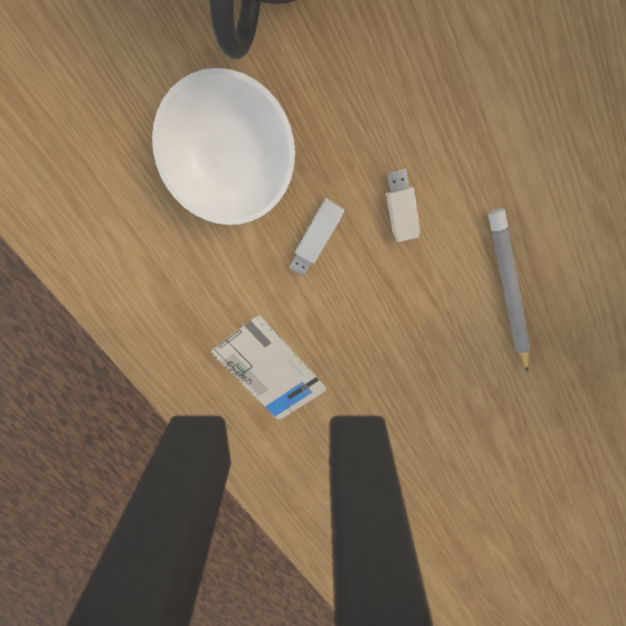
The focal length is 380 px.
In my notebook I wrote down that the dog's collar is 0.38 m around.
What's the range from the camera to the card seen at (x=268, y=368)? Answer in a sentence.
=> The card seen at (x=268, y=368) is at a depth of 0.31 m.
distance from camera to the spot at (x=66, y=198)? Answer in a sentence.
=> The depth of the spot at (x=66, y=198) is 0.26 m.
